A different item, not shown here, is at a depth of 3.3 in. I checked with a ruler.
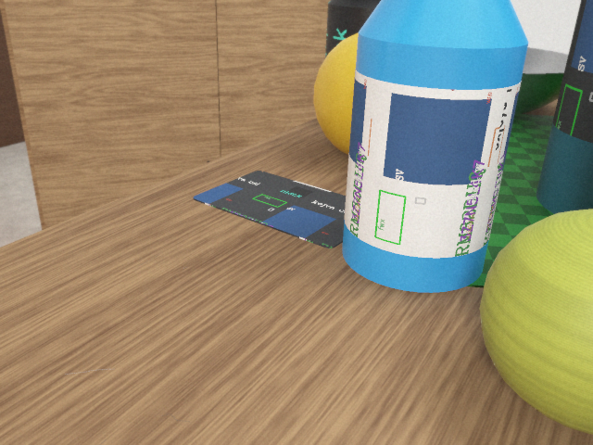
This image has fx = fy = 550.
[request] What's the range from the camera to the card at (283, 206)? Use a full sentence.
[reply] In camera coordinates, the card at (283, 206) has a depth of 10.9 in.
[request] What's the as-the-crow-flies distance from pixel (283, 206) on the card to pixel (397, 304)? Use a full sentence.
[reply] The Euclidean distance from pixel (283, 206) on the card to pixel (397, 304) measures 3.7 in.
